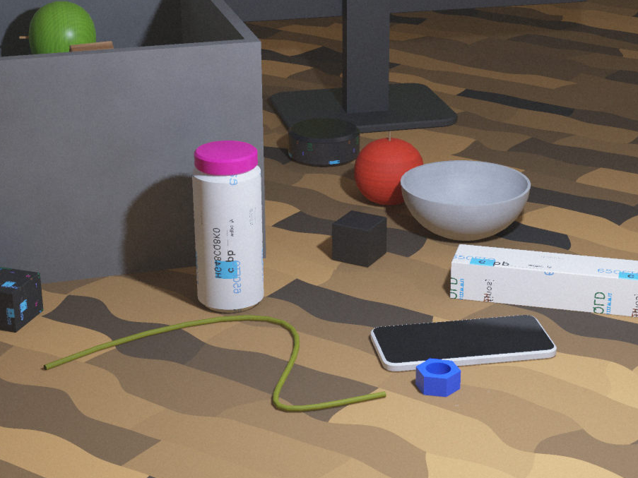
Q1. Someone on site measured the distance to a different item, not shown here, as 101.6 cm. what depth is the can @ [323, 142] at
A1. 162.8 cm

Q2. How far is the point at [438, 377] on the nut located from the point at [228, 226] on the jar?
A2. 24.3 cm

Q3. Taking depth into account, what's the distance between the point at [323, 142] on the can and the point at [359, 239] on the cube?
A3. 28.4 cm

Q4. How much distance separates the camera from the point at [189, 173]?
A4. 134.5 cm

